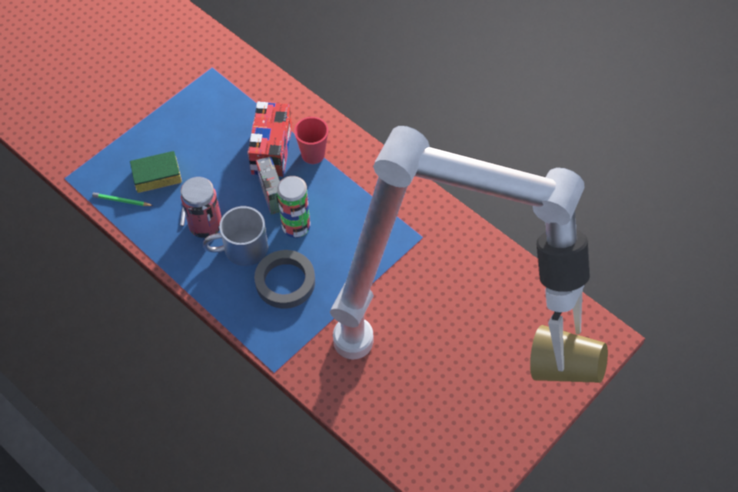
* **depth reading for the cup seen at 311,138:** 2.17 m
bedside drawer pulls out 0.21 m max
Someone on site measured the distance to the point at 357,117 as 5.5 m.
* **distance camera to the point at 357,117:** 5.5 m
